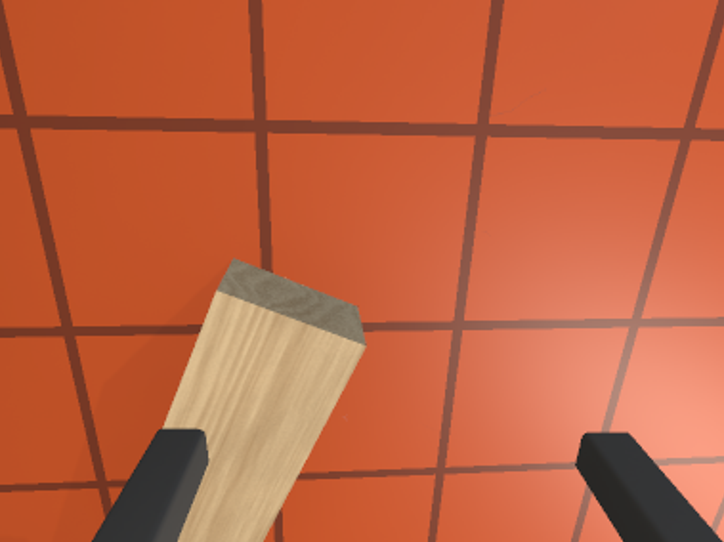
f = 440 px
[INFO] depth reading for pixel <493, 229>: 5.2 inches
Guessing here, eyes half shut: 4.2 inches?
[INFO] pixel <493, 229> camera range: 5.2 inches
